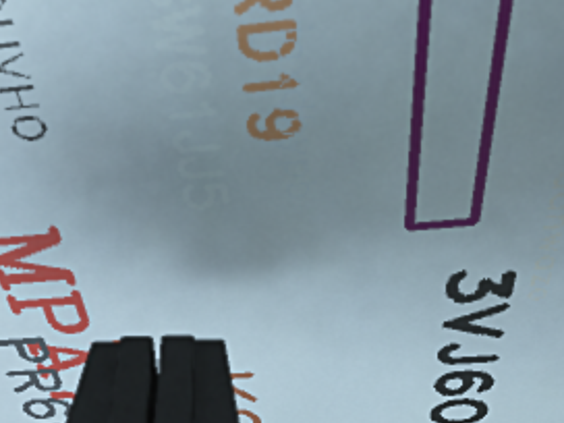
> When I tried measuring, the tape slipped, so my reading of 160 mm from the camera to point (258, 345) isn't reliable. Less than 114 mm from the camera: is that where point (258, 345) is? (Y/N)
N
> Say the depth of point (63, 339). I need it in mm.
133 mm
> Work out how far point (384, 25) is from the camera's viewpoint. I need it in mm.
99 mm
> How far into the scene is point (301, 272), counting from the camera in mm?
126 mm
